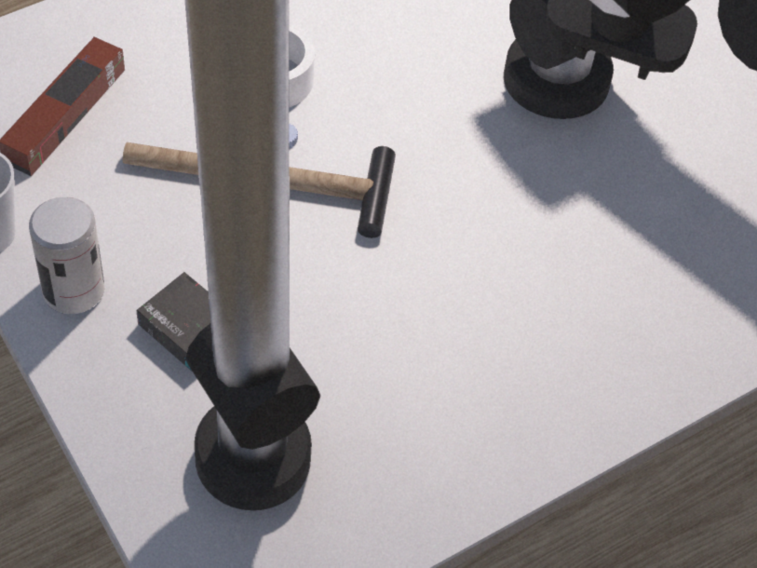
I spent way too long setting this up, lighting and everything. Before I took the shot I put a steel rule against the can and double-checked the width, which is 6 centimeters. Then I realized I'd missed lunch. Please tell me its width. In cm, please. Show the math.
Real size = 6.0 cm (given)
So the width is 6.0 cm.
